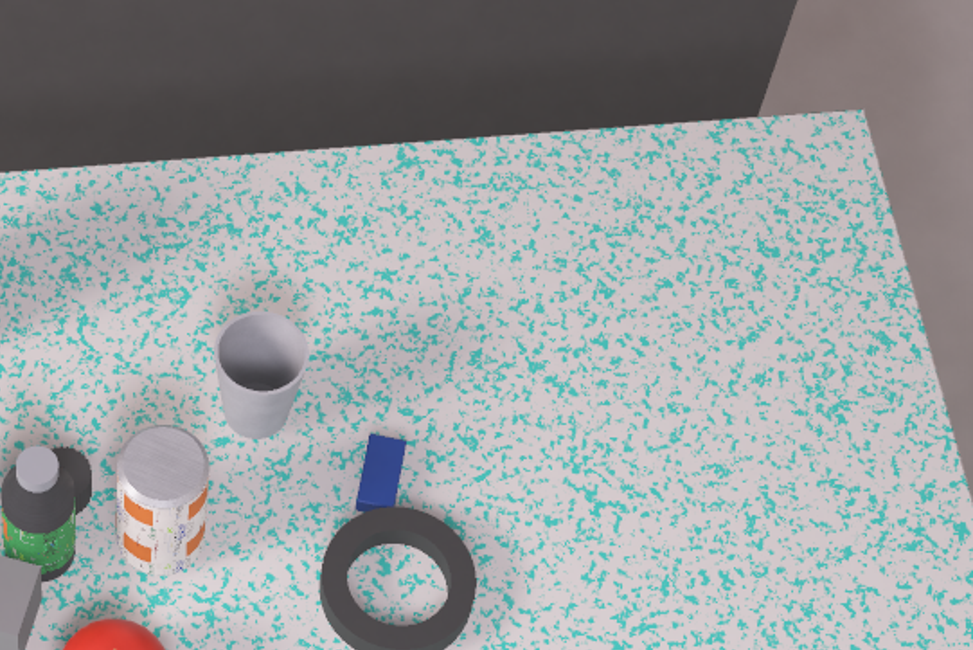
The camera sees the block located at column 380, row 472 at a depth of 222cm.
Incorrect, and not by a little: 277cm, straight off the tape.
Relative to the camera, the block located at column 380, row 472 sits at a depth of 277cm.
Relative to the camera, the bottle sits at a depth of 262cm.
